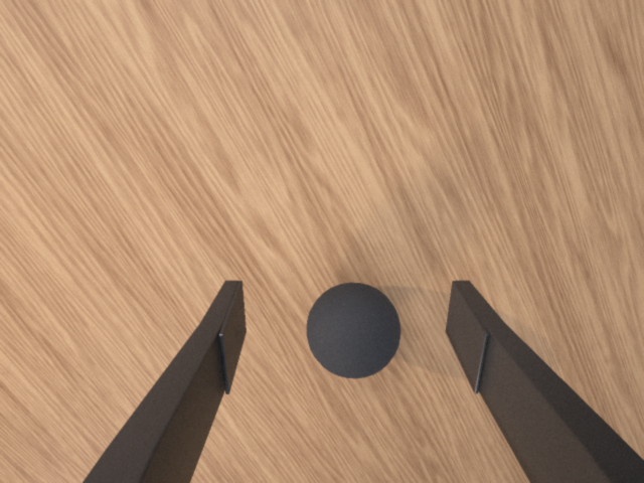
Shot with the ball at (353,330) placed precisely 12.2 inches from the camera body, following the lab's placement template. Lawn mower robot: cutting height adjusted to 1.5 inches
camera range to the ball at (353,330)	12.2 inches
